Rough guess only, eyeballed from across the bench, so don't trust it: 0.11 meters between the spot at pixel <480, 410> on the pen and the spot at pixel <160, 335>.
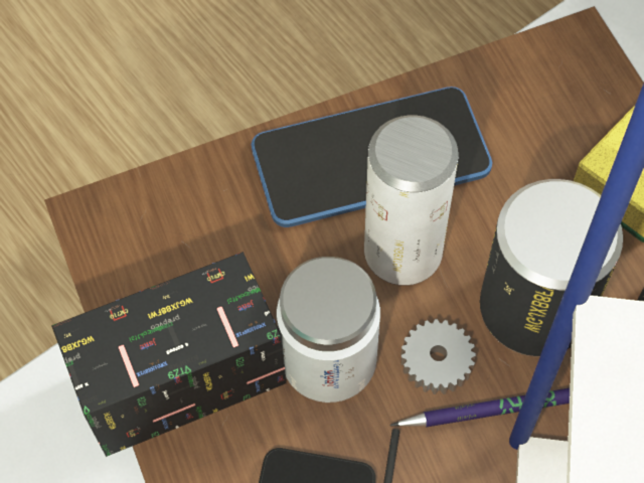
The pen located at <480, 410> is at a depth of 0.79 meters.
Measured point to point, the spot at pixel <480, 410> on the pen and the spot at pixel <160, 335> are 0.21 meters apart.
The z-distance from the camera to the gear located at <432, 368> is 0.8 meters.
